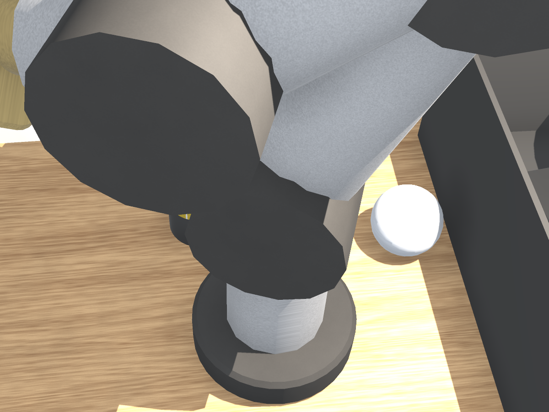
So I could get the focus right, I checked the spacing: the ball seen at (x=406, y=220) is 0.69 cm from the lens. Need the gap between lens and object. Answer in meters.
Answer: That 0.69 cm doesn't fit this picture. I'd estimate 0.694m.
